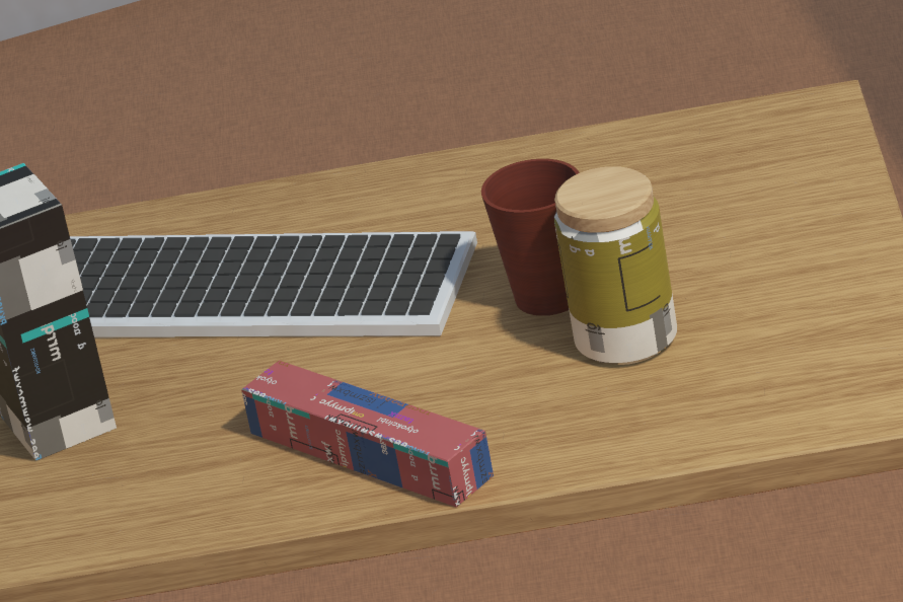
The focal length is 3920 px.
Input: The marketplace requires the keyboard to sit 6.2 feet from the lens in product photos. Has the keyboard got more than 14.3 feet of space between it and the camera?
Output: No.
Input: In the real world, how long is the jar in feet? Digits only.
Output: 0.5
